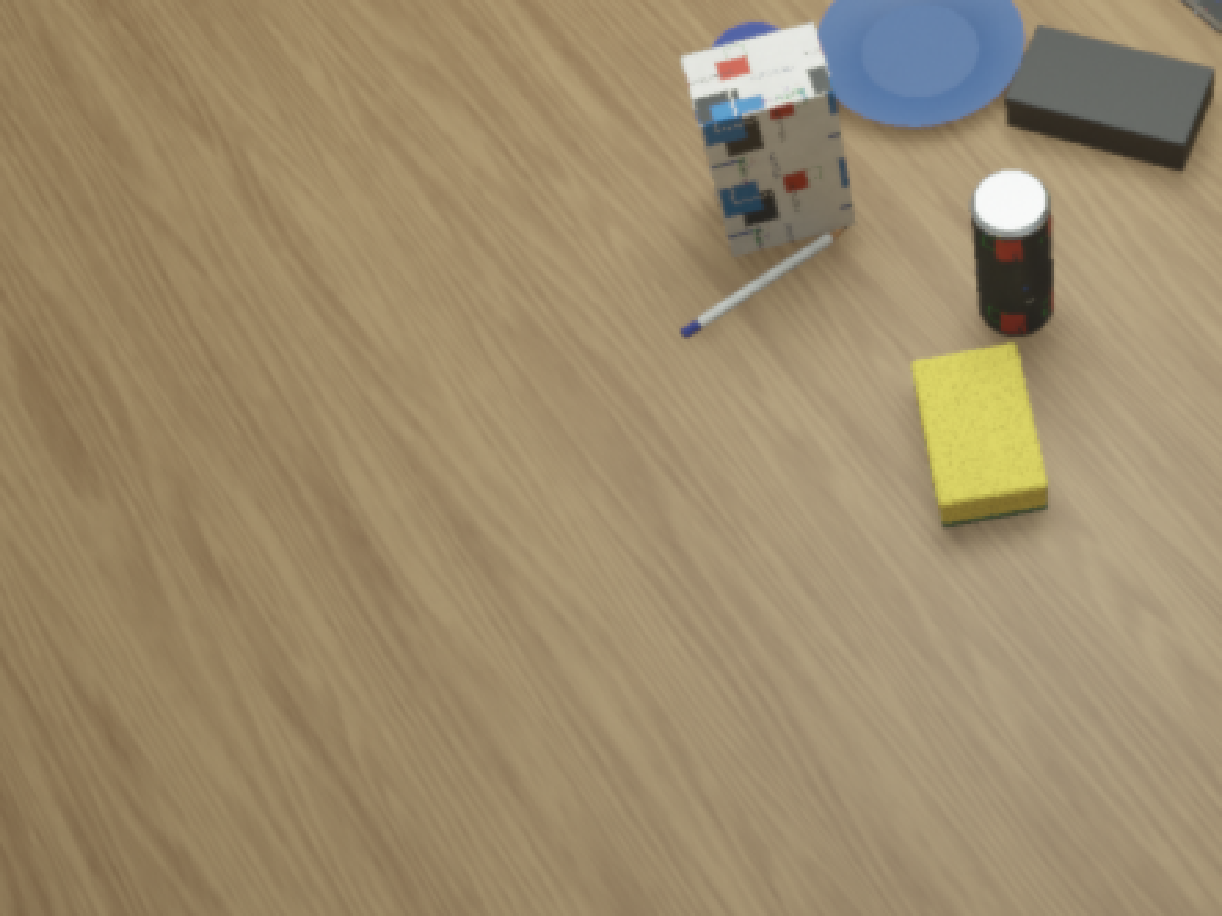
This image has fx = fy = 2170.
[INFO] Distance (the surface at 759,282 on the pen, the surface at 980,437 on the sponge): 22 cm
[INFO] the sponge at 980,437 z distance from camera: 144 cm
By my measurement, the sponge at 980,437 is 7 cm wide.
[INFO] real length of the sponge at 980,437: 11 cm
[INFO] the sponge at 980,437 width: 7 cm
